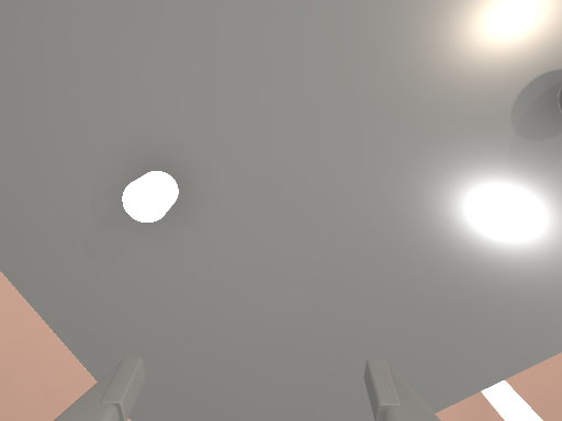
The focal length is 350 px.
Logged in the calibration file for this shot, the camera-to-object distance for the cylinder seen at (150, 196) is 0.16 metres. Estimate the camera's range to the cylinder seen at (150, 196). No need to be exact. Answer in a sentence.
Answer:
Relative to the camera, the cylinder seen at (150, 196) sits at a depth of 0.16 metres.
